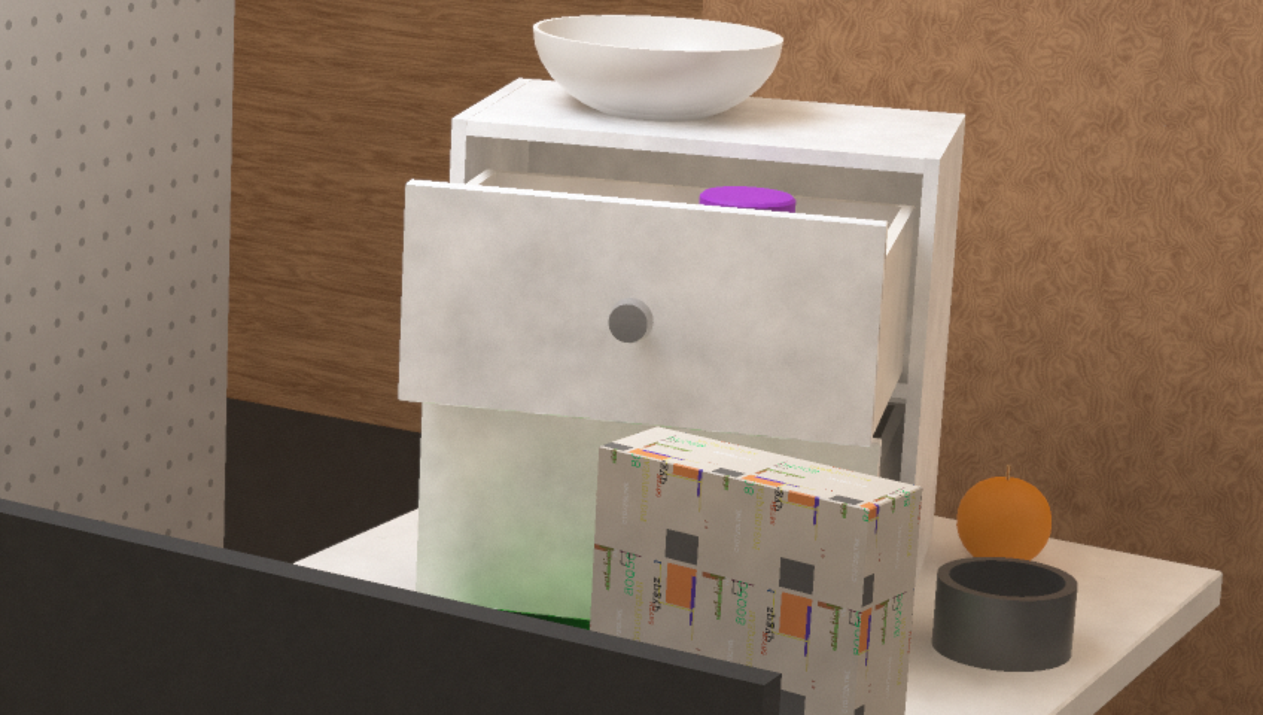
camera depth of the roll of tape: 1.92 m
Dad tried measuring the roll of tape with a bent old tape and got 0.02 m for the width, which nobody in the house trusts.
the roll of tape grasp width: 0.09 m
